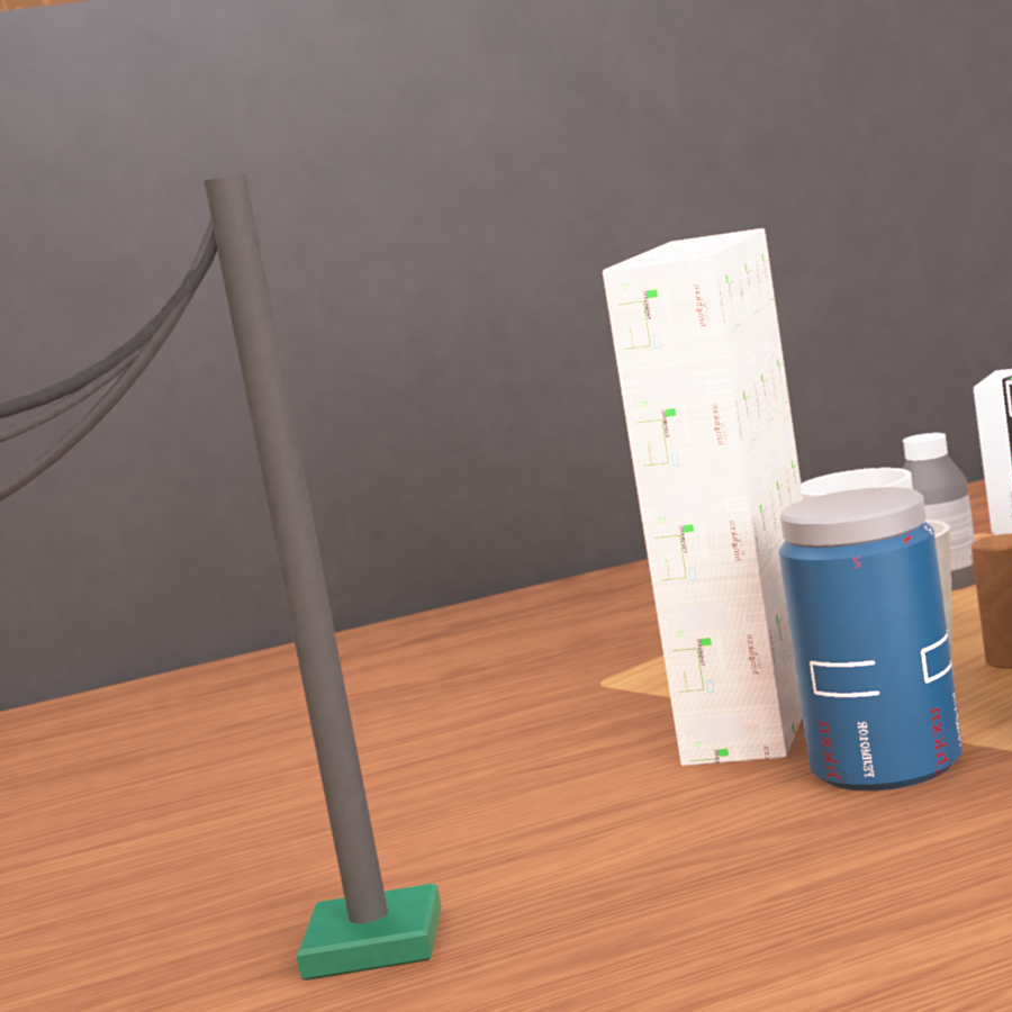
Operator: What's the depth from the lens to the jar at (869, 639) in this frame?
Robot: 97.9 cm
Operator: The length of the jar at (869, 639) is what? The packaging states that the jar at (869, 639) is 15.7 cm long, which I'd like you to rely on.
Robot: 15.7 cm
